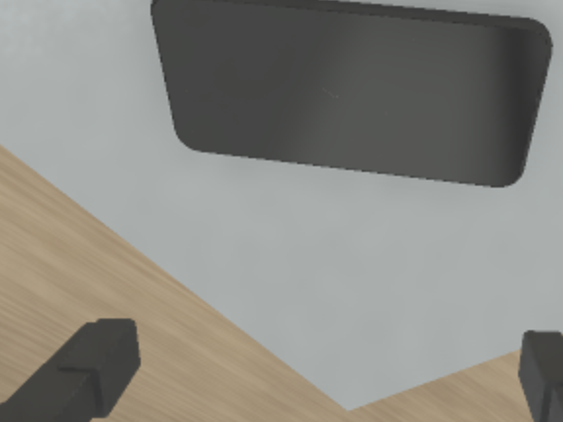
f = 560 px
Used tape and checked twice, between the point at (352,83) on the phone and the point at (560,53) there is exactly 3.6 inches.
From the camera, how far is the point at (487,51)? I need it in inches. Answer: 8.6 inches.
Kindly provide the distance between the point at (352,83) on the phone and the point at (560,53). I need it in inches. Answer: 3.6 inches.
